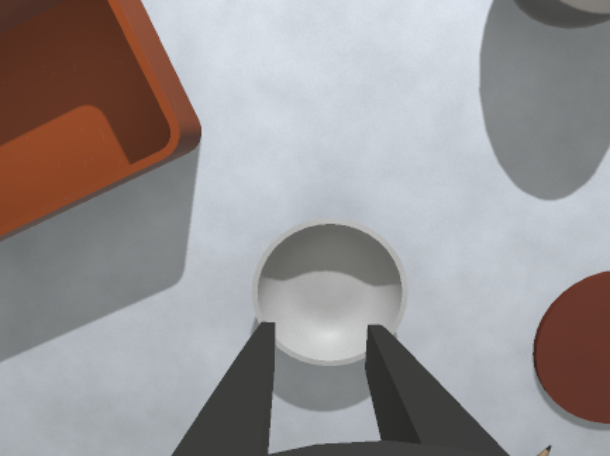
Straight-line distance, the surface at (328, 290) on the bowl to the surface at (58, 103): 176mm.
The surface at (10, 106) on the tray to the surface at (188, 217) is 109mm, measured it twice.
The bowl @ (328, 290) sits 264mm from the camera.
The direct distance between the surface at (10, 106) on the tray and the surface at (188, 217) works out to 109mm.
